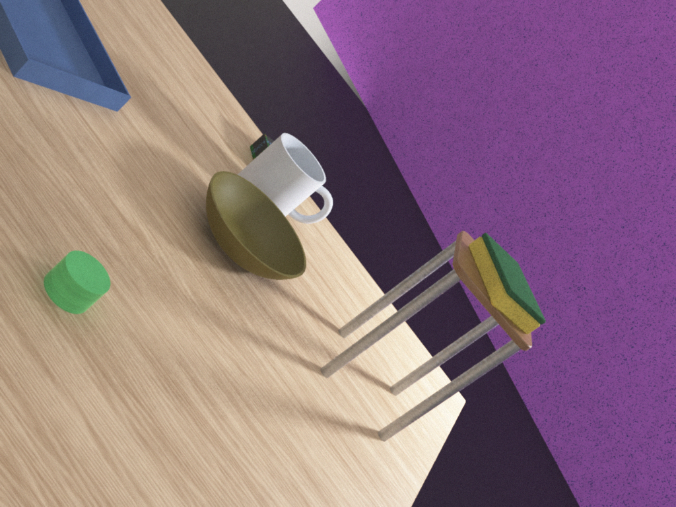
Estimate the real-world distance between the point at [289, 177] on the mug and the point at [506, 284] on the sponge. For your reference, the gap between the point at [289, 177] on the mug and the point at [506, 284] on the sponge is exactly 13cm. 13cm
